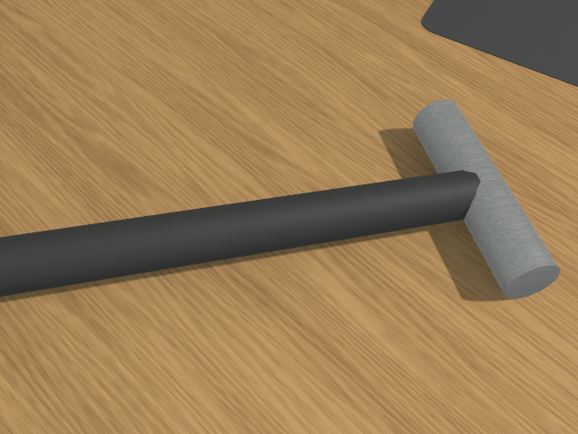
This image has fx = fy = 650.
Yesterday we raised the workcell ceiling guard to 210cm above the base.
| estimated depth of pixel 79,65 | 37.5cm |
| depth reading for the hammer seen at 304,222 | 29cm |
